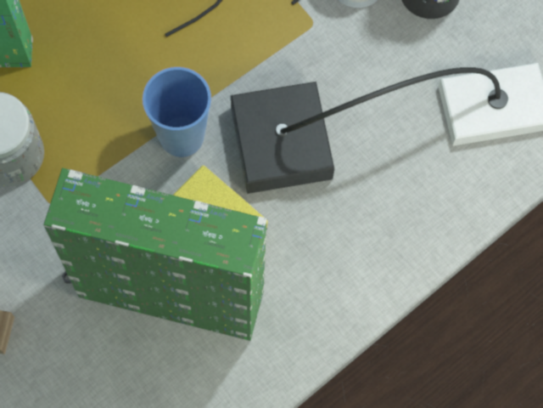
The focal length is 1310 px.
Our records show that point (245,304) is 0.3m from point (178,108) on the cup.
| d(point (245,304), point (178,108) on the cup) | 0.3m |
